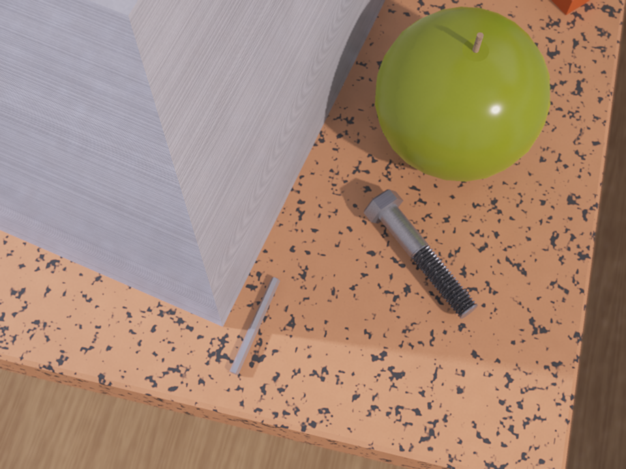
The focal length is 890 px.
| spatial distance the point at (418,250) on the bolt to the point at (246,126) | 4.7 in |
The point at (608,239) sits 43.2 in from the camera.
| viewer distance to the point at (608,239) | 43.2 in |
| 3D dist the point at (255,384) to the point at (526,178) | 6.2 in |
